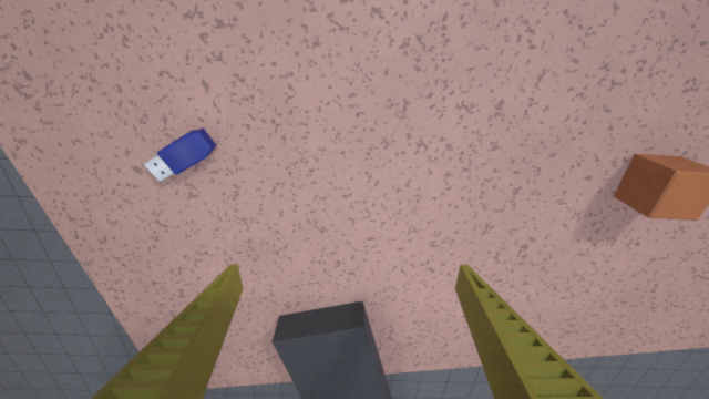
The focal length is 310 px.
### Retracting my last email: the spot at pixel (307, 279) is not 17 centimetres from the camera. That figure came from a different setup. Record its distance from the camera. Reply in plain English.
Roughly 21.4 centimetres from the viewpoint.

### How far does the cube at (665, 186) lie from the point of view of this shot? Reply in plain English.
15.4 centimetres, roughly.

